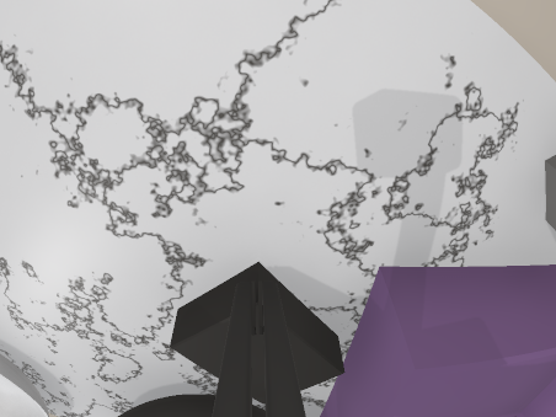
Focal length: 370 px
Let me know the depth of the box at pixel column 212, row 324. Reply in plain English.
That's 146 millimetres.
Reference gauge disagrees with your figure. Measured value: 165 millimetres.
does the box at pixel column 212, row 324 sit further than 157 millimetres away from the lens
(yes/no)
Yes.
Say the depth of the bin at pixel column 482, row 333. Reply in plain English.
It's 148 millimetres away.
